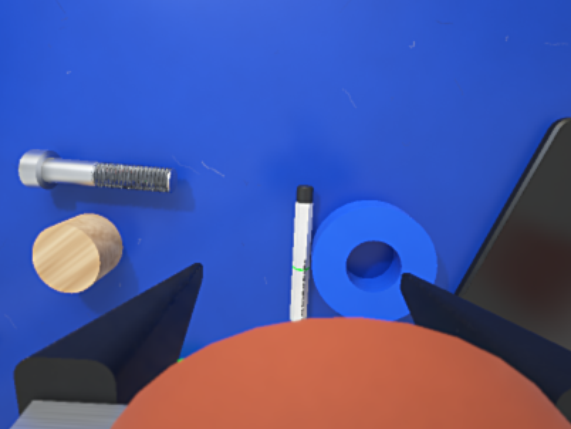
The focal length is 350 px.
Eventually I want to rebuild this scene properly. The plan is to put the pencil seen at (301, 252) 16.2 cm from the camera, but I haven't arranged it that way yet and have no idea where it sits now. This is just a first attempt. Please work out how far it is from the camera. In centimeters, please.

roughly 22.2 cm

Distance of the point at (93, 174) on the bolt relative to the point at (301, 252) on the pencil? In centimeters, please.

roughly 13.5 cm

